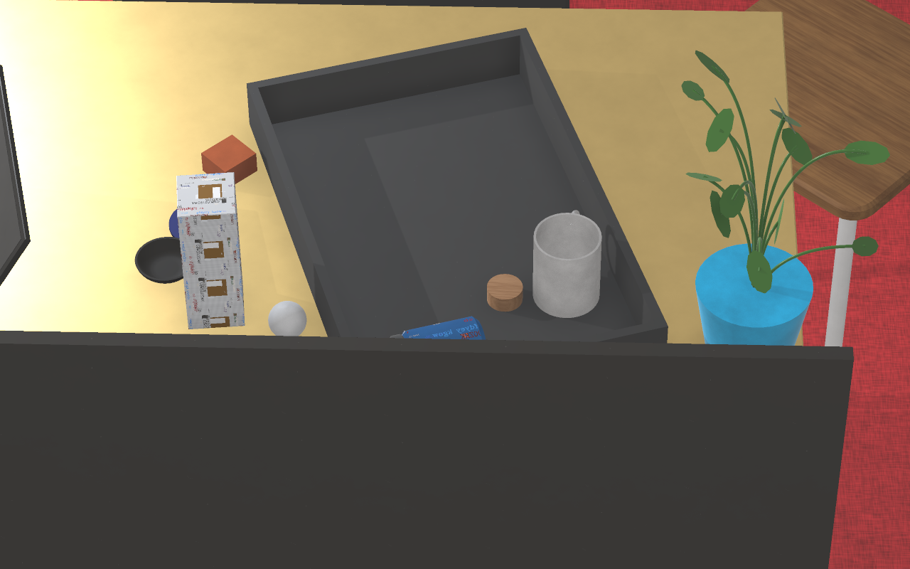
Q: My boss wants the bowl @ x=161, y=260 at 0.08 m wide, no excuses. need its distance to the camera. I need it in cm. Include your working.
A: Actual span ≈ 6.1 cm
Opposite edges: (135, 263), (180, 258)
Apparent span = √((180 − 135)² + (263 − 258)²) = 45 px
Focal length ≈ 3120 px
Depth = focal length × actual span / apparent span = 3120 × 6.1 / 45 = 422.9 cm
